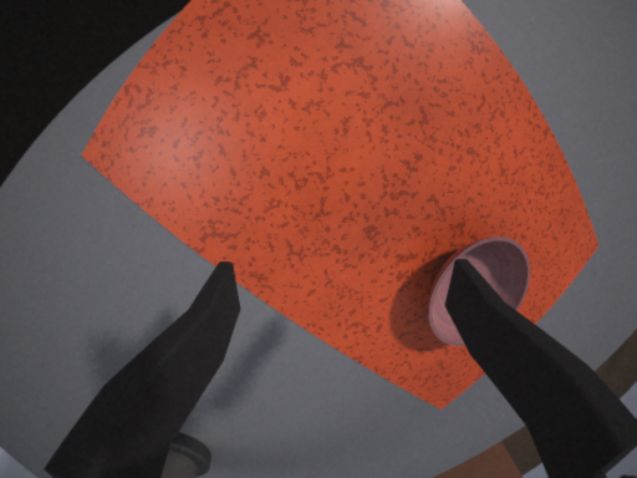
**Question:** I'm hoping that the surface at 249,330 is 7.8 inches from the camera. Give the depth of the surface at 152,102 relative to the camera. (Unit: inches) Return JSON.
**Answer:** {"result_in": 6.9}

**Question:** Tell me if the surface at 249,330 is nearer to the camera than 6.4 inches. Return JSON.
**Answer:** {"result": false}

